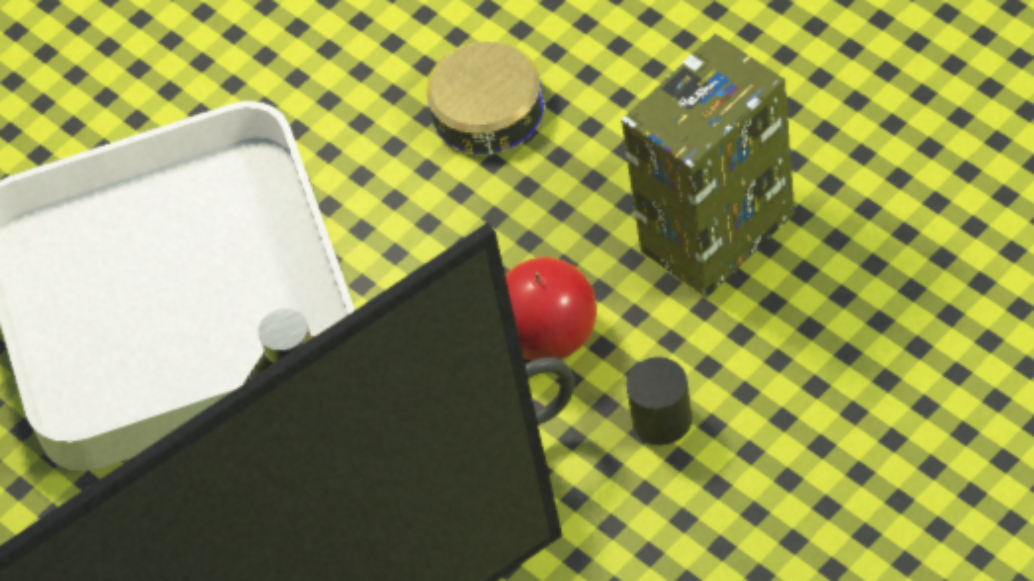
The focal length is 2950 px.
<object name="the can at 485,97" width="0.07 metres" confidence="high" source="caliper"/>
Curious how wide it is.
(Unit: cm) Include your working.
Physical size = 7.0 cm, as given
No estimate is needed, so the answer is 7.0 cm.
